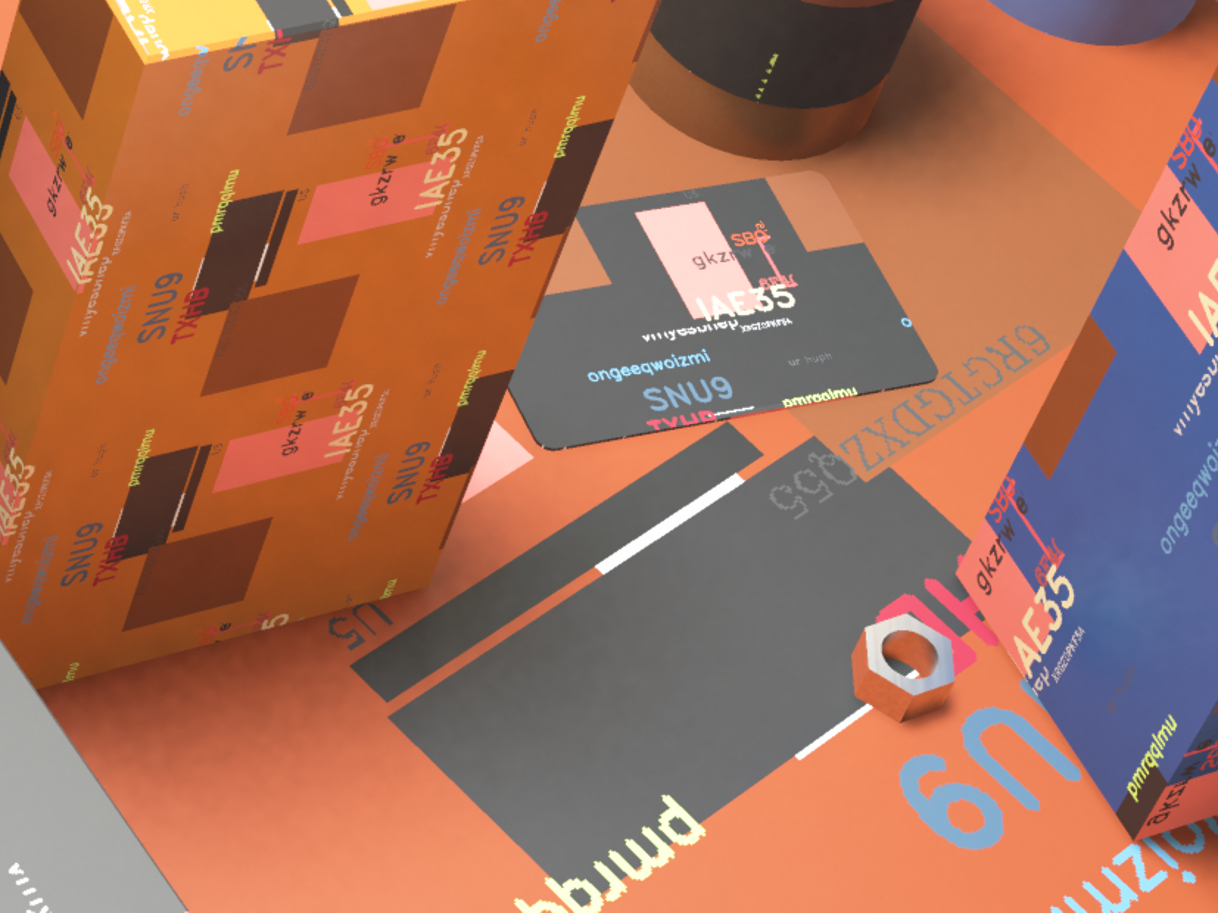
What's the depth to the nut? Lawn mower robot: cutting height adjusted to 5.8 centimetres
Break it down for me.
Actual size ≈ 1.8 cm
Opposite edges: (858, 641), (947, 694)
Size in the image = √((947 - 858)² + (694 - 641)²) = 104 px
Focal length ≈ 5210 px
Distance from the camera = focal length × actual size / size in the image = 5210 × 1.8 / 104 = 90.2 cm
